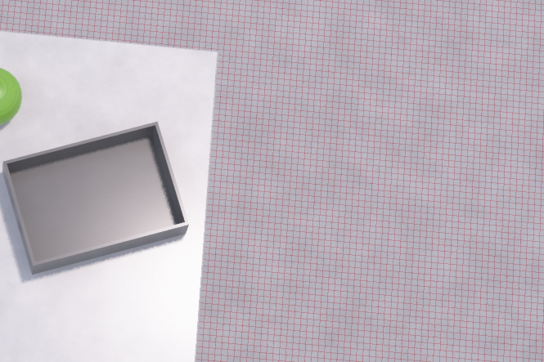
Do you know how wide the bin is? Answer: 0.17 metres
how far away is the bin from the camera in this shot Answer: 3.2 metres
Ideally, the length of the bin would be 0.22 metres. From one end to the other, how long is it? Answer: 0.23 metres
